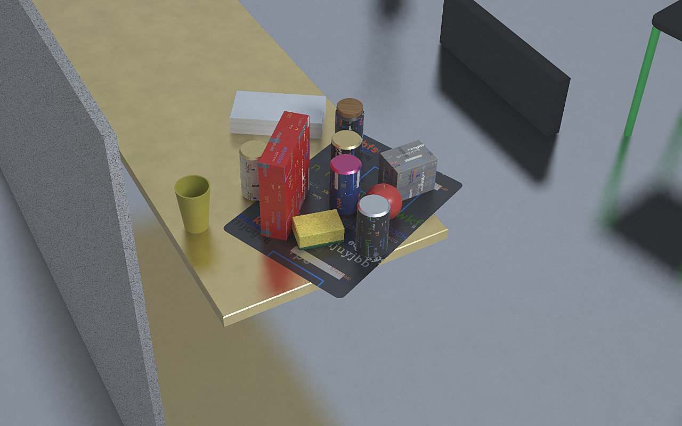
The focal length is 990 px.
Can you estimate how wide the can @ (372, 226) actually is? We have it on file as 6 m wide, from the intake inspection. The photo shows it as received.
Roughly 6 centimetres. The 6 m figure must have the wrong number or unit.

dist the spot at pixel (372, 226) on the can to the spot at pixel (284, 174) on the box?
20 centimetres

